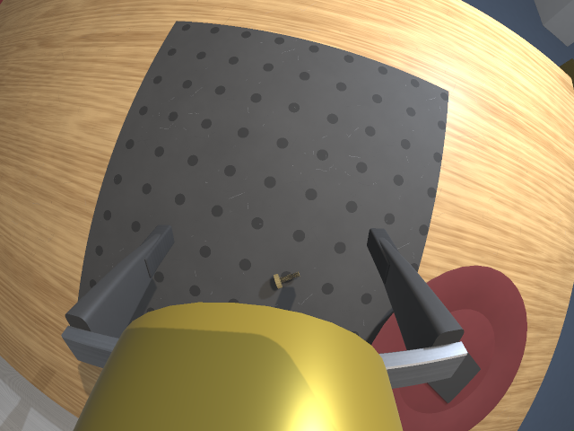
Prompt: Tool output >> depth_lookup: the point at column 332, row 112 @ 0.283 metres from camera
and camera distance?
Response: 0.283 metres.

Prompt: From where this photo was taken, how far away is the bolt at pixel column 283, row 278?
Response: About 0.261 metres.

